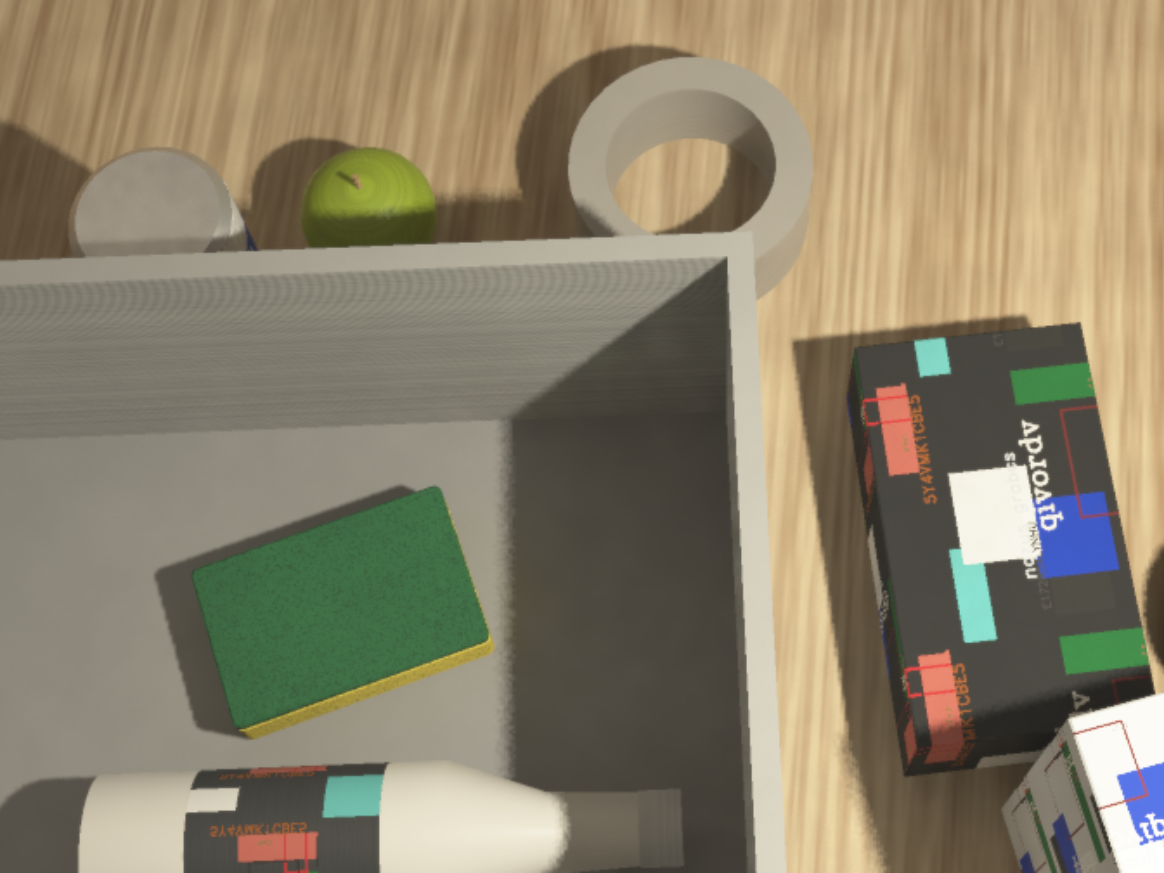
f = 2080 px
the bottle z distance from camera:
79.8 centimeters.
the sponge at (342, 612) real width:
7.5 centimeters.
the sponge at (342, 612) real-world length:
11 centimeters.
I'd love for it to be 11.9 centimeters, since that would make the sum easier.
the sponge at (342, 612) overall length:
11 centimeters.
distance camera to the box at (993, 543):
84 centimeters.
